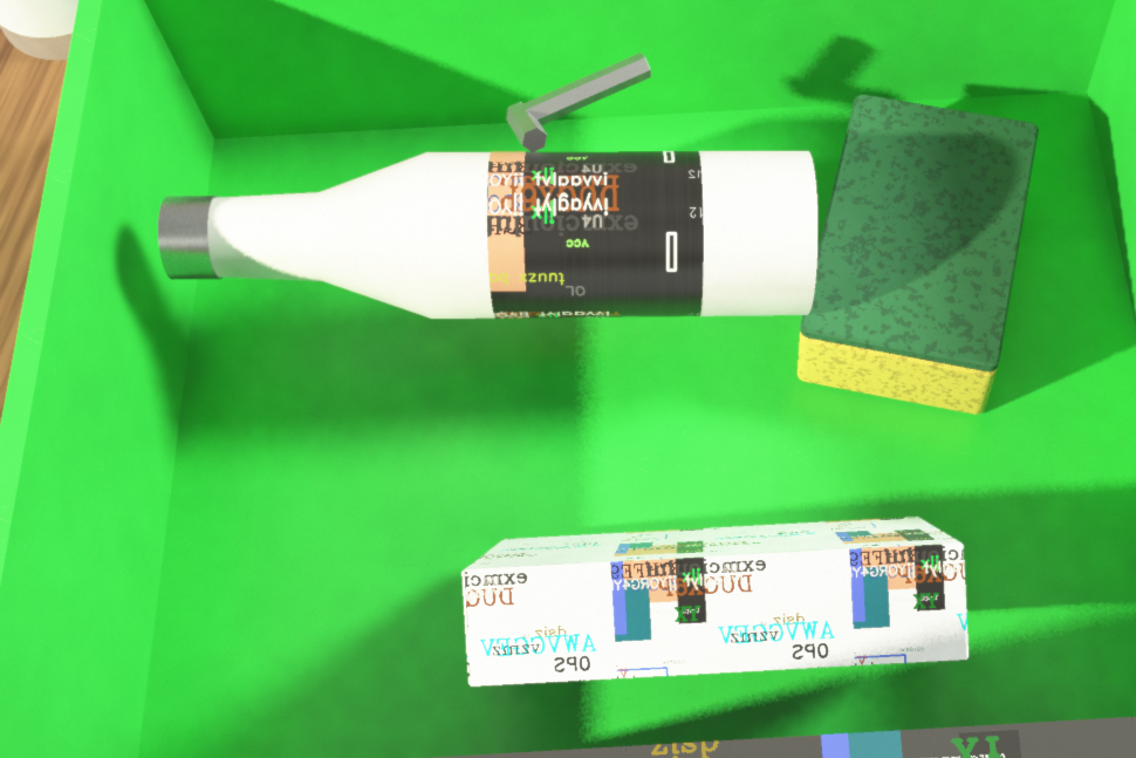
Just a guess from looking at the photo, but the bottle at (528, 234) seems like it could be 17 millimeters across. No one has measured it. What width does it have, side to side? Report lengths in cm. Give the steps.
Distance from the camera ≈ 53.1 cm
Opposite edges: (487, 152), (487, 318)
Span in pixels = 318 − 152 = 166 px
Focal length ≈ 1490 px
Actual span = distance from the camera × span in pixels / focal length = 53.1 × 166 / 1490 = 5.9 cm
